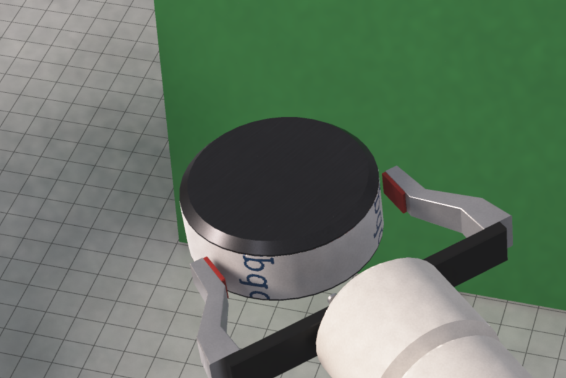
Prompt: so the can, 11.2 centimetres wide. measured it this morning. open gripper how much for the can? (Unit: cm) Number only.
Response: 11.2

